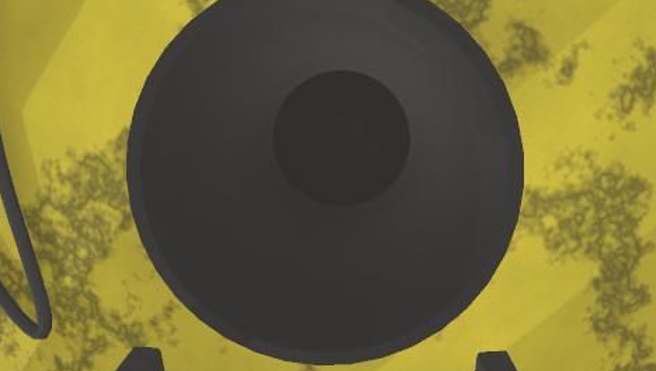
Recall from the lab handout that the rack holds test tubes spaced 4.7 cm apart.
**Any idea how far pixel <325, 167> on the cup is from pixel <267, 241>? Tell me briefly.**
Straight-line distance, pixel <325, 167> on the cup to pixel <267, 241>: 4.4 cm.

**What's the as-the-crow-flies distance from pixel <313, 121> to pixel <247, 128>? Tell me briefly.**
Measured in 3D, the distance from pixel <313, 121> to pixel <247, 128> is 2.9 cm.

